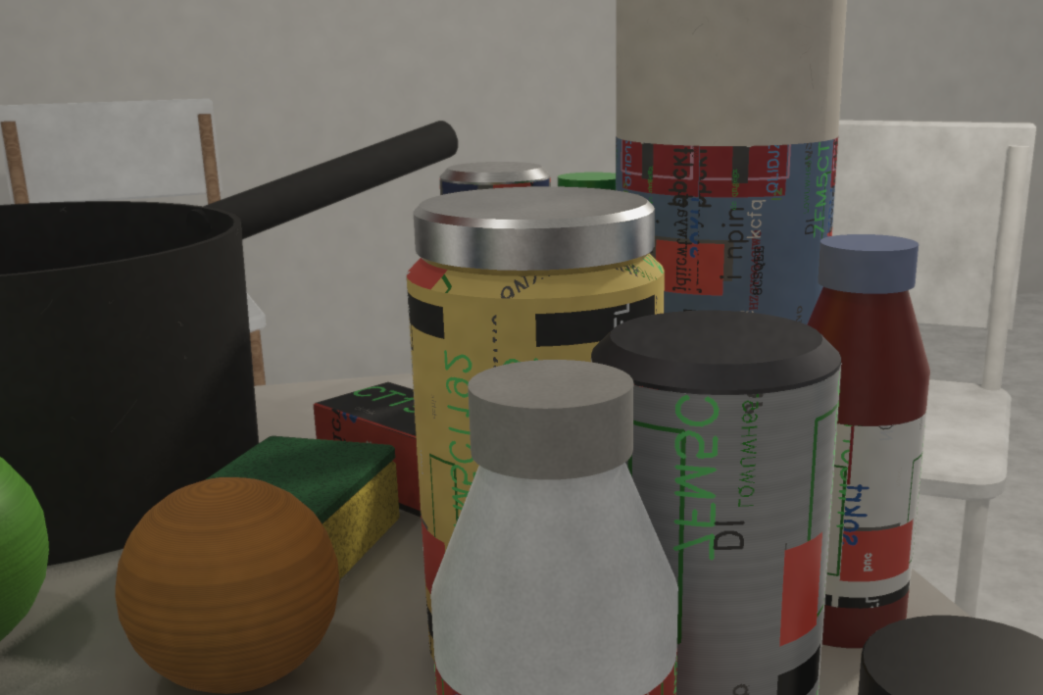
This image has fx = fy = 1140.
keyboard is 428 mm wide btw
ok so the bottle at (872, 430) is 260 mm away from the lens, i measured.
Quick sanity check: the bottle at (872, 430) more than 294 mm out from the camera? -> No
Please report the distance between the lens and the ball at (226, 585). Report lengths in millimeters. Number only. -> 238
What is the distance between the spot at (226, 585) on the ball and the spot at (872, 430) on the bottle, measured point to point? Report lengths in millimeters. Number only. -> 146
